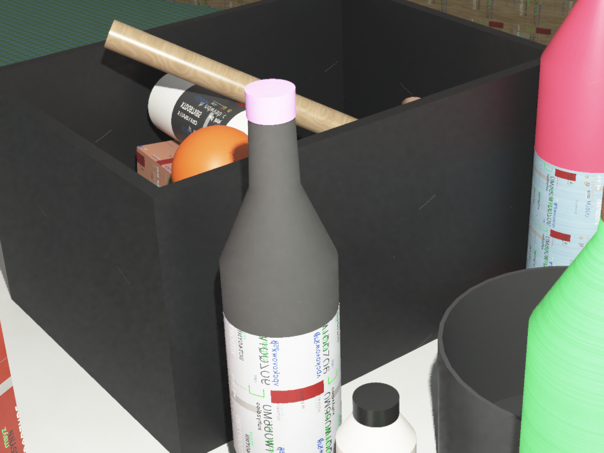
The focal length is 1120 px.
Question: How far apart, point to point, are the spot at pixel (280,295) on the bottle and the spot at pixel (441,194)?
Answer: 25 cm

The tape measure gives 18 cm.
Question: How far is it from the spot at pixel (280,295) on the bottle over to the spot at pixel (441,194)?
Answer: 18 cm

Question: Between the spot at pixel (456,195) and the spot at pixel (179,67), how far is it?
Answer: 18 cm

